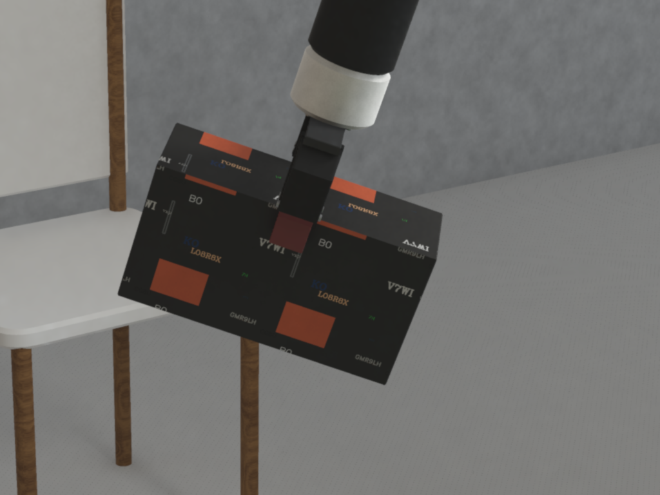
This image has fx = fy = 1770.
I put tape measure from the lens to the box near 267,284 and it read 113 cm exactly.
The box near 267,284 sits 113 cm from the camera.
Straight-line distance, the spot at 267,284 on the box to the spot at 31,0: 167 cm.
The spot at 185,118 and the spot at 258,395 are 150 cm apart.
